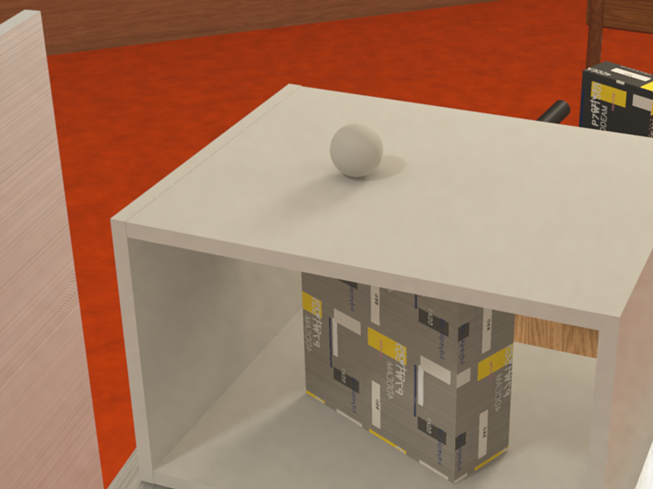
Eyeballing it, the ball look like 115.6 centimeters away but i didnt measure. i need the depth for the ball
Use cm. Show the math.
True span ~ 3.9 cm
Opposite edges: (337, 130), (375, 168)
Span in the image = sqrt((375 - 337)**2 + (168 - 130)**2) = 54 px
Focal length ~ 1300 px
Depth = focal length * true span / span in the image = 1300 * 3.9 / 54 = 93.9 cm
